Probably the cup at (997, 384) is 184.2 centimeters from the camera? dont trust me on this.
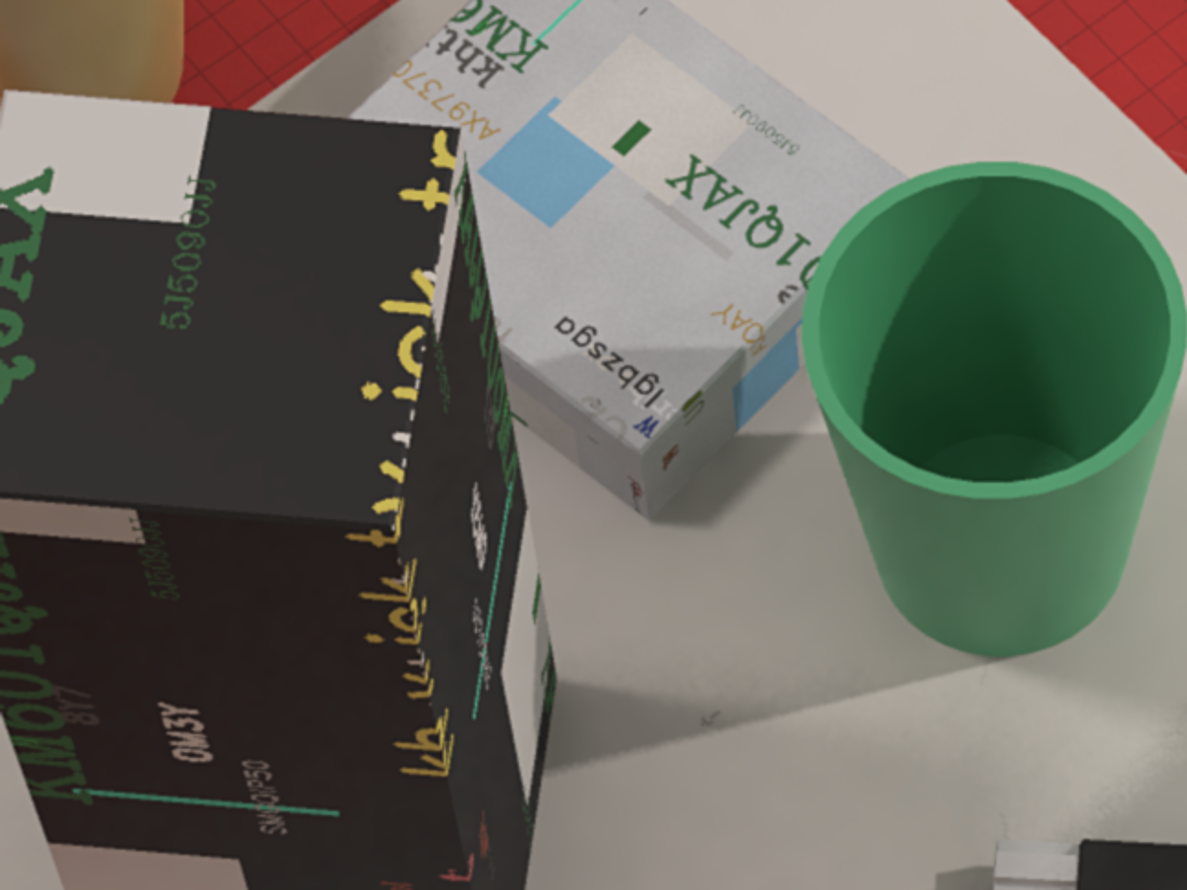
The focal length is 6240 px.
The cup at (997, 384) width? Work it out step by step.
Depth ≈ 108.2 cm
Endpoints: (841, 462), (1186, 339)
Apparent span = √((1186 - 841)² + (462 - 339)²) = 366 px
Real span = depth · apparent span / focal length = 108.2 · 366 / 6240 = 6.3 cm
